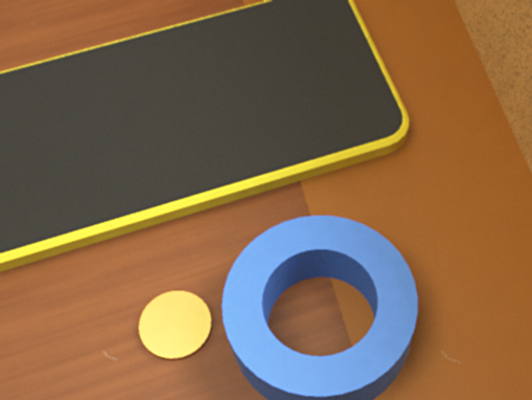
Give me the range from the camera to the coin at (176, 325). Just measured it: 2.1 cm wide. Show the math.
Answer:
Real size = 2.1 cm (as stated)
Edge pixels: (139, 325), (211, 325)
Size in the image = 211 - 139 = 72 px
Focal length: about 800 px
Distance = focal length * real size / size in the image = 800 * 2.1 / 72 = 23.3 cm
